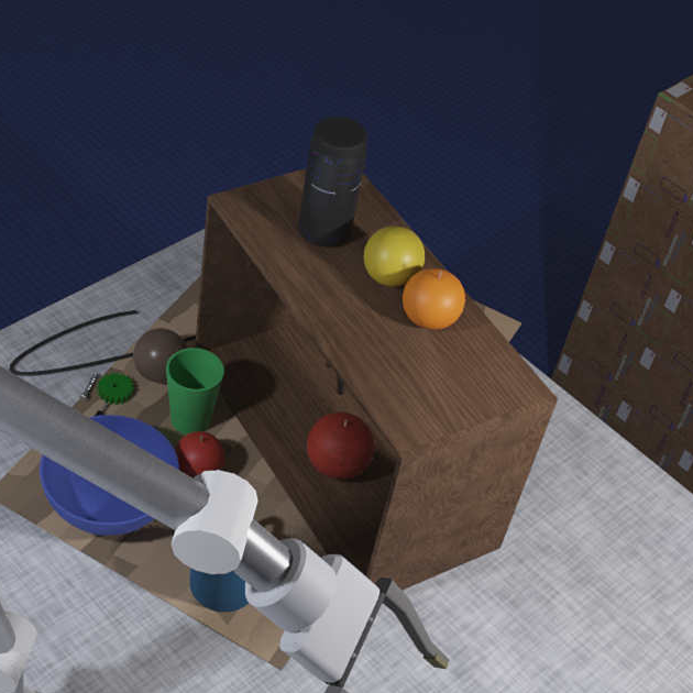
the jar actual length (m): 0.15
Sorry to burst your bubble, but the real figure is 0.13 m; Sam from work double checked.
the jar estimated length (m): 0.13
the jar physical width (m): 0.05
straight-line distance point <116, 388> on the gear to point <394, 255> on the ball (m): 0.38
